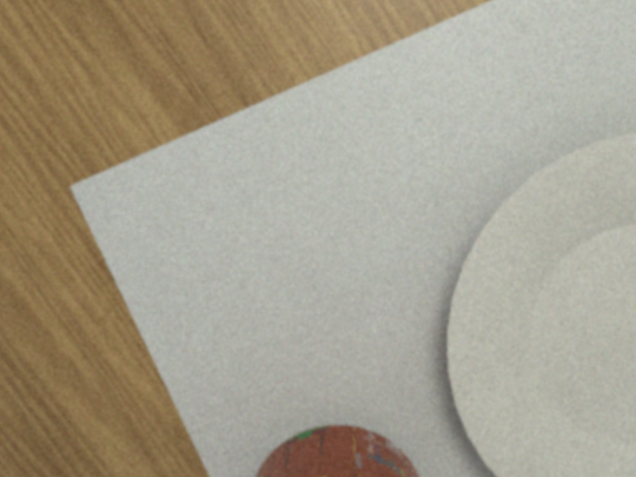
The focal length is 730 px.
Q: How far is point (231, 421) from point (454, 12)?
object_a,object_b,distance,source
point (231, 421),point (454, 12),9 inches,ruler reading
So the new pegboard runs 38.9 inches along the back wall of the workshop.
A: The stated value is 9 inches.
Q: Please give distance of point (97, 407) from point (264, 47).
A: It comes to 7.7 inches.
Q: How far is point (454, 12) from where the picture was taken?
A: It's 13.9 inches away.
